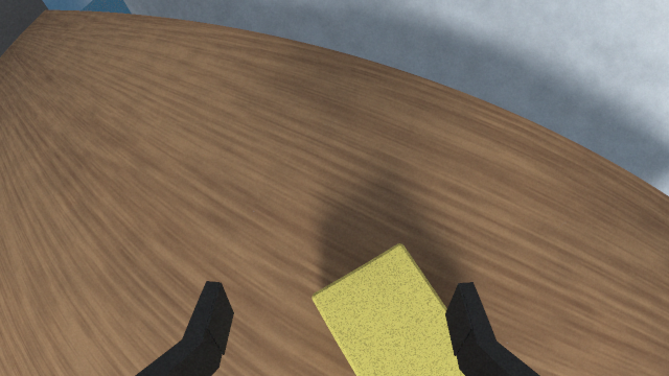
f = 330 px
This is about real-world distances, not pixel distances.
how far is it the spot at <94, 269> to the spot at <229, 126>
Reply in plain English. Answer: 189mm
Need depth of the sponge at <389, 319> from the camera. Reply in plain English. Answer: Looks like 170mm.
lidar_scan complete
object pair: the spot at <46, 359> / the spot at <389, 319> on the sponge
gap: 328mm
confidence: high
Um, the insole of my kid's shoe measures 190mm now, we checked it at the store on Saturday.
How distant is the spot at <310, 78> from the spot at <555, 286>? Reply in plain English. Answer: It comes to 280mm.
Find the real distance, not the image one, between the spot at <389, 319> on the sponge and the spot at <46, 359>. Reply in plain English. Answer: Straight line: 328mm.
